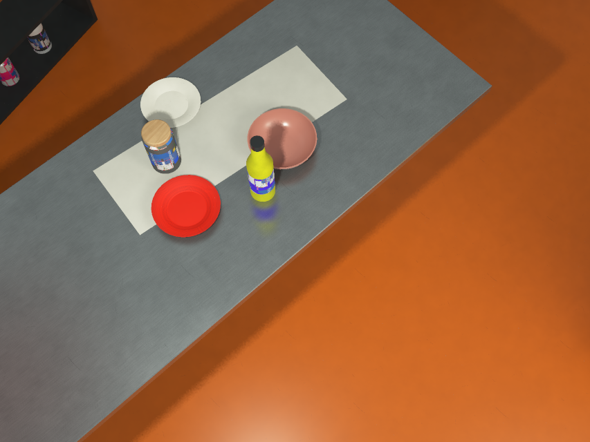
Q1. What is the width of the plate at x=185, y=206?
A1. About 0.16 metres

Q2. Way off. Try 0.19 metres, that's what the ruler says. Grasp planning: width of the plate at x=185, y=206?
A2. 0.19 metres

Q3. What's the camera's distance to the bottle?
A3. About 1.85 metres

